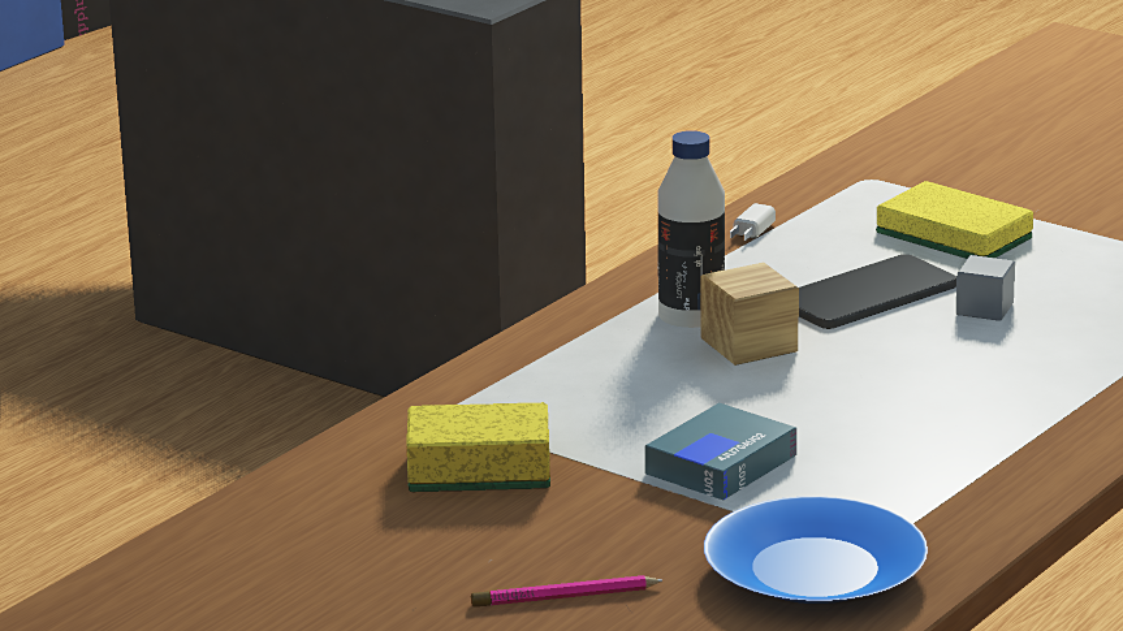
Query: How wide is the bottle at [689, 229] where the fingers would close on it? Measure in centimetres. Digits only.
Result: 5
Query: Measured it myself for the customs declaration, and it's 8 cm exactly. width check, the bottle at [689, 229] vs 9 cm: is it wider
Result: Nope.
